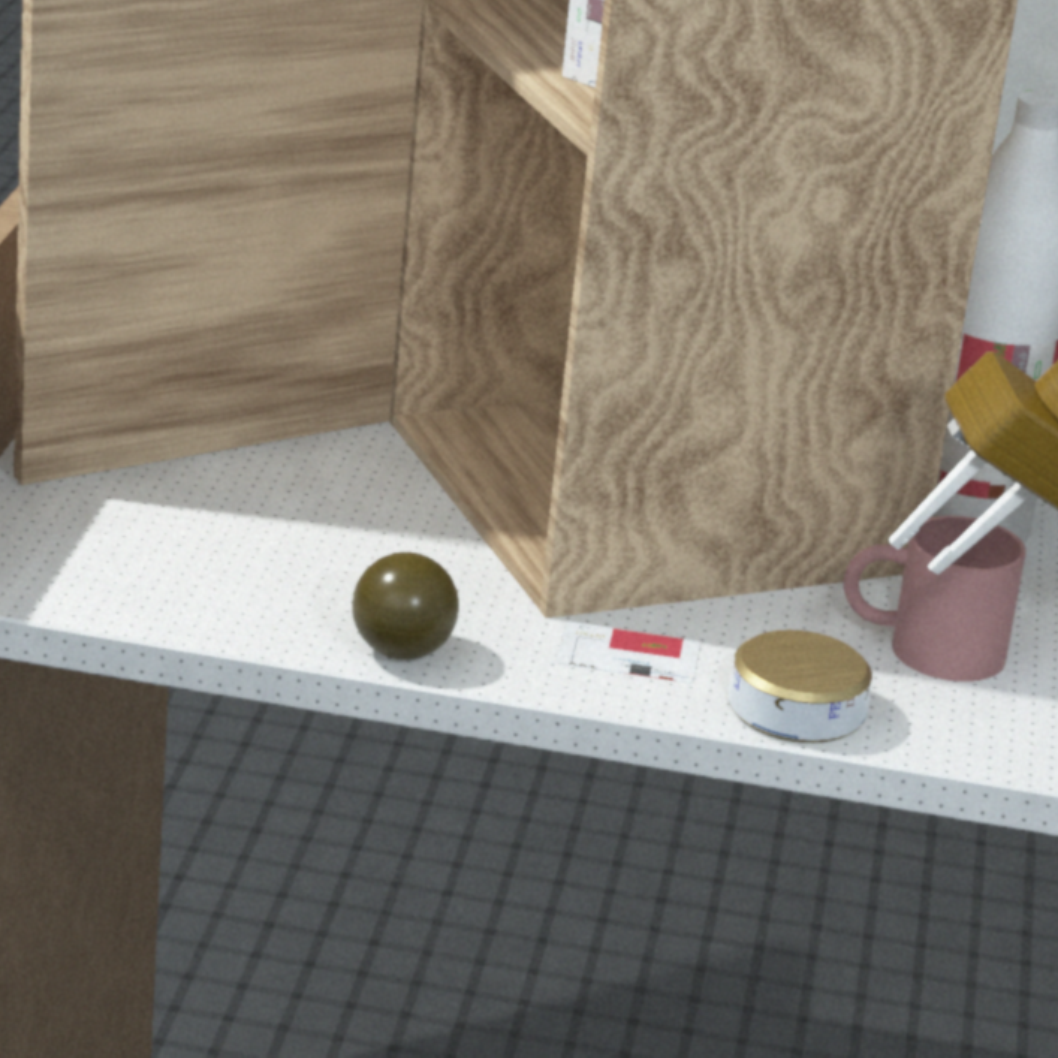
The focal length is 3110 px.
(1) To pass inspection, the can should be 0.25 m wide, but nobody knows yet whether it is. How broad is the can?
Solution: 0.08 m
